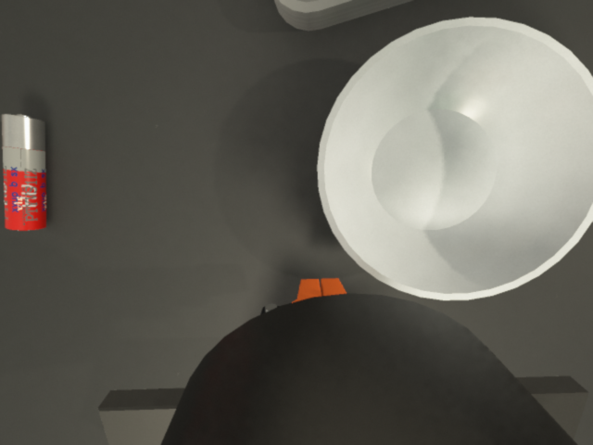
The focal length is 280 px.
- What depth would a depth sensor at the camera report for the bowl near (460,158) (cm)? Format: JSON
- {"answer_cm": 14.3}
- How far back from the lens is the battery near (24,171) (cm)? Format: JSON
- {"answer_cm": 16.1}
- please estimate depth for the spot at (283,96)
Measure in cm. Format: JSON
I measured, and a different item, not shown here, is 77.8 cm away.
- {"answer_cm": 15.3}
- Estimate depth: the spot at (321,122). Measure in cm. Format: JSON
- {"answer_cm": 15.2}
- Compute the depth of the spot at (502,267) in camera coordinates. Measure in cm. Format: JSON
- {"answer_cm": 12.8}
